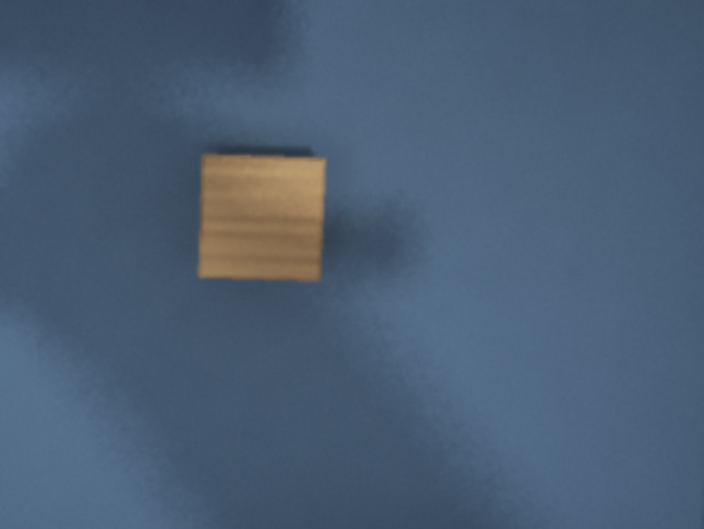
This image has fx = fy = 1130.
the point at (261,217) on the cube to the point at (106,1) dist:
7.2 centimetres
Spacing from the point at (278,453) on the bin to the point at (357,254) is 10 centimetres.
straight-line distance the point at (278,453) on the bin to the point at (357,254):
10 centimetres
